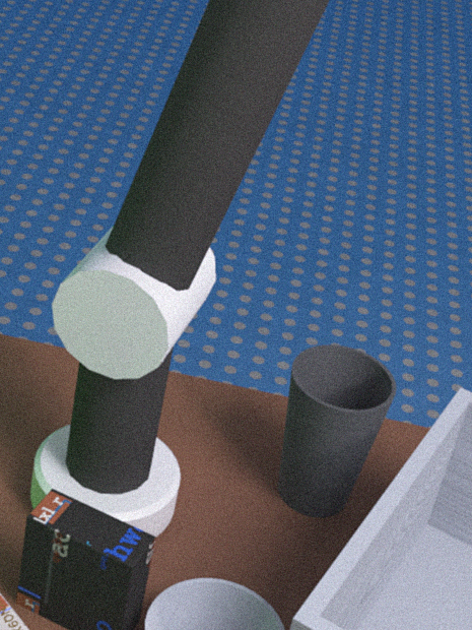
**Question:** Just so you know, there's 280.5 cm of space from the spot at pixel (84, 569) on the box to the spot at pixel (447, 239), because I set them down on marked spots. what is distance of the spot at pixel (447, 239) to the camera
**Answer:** 362.8 cm from the camera.

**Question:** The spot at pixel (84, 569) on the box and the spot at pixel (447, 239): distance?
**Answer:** 280.5 cm

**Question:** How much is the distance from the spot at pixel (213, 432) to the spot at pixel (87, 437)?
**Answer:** 19.7 cm

